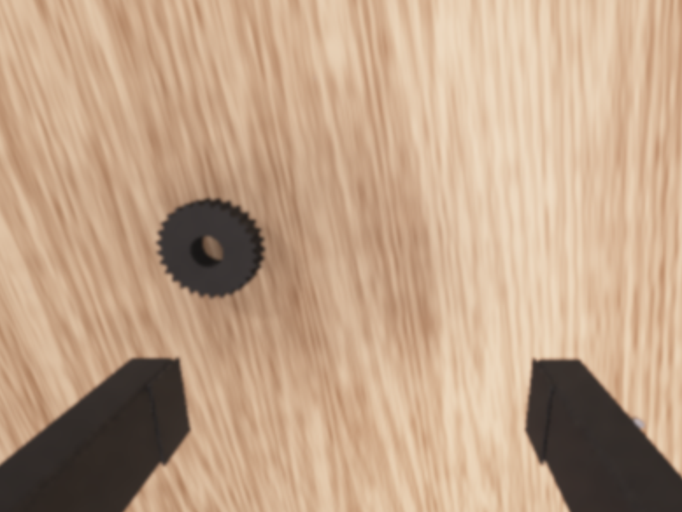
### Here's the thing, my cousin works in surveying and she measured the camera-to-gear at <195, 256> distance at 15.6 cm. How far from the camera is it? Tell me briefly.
15.6 cm, going by the figure you gave.

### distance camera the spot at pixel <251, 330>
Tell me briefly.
17 cm from the camera.

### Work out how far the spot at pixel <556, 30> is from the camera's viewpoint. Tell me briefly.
12.7 cm.

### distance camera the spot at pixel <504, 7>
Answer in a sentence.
The depth is 12.8 cm.

